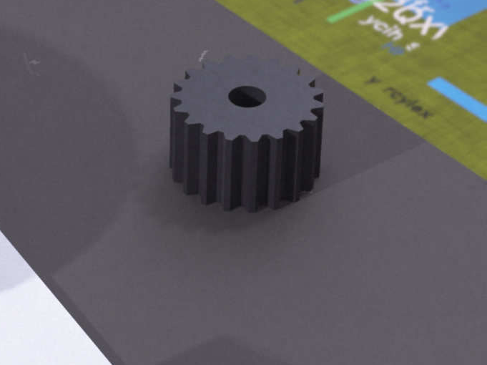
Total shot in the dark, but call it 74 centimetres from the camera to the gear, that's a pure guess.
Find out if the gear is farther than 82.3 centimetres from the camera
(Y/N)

N

